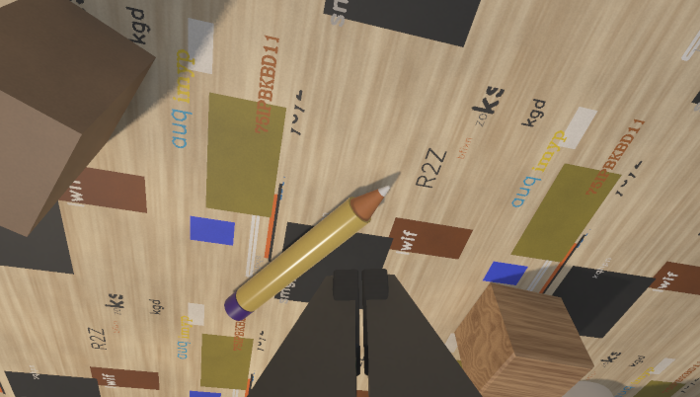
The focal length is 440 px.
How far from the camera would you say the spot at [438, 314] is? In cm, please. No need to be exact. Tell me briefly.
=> It's 30 cm away.
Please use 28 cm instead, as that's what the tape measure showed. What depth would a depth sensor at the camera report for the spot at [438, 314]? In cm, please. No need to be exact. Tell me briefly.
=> The depth is 28 cm.
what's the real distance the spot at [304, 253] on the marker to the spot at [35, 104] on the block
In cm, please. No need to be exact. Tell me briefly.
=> I get 13 cm.
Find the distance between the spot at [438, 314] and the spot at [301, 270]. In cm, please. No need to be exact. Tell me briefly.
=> It comes to 10 cm.
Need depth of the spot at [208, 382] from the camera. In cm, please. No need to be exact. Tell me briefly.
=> 32 cm.
